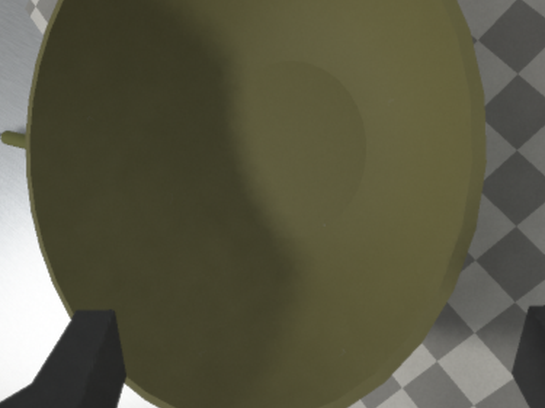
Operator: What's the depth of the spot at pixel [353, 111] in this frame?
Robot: 19.5 cm
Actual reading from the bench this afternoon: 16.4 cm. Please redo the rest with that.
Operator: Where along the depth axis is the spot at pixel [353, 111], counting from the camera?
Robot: 16.4 cm
